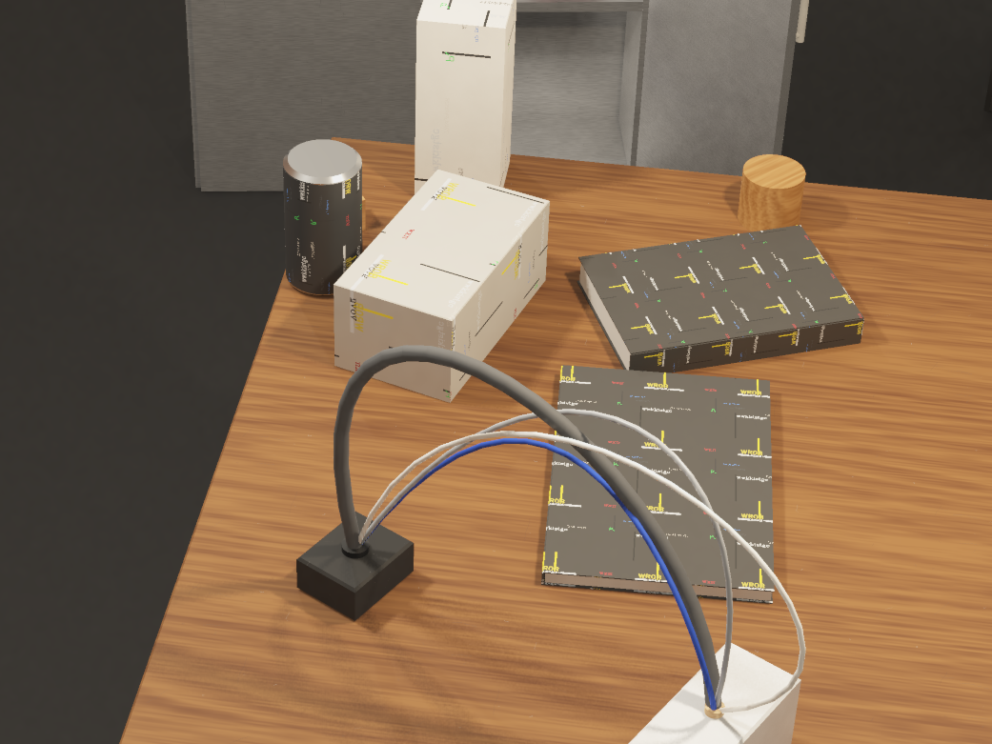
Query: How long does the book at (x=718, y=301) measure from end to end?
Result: 21 centimeters
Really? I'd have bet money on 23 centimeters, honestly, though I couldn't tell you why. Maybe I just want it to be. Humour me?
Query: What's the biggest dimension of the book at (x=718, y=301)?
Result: 21 centimeters
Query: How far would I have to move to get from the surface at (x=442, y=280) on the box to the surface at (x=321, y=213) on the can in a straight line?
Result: 13 centimeters
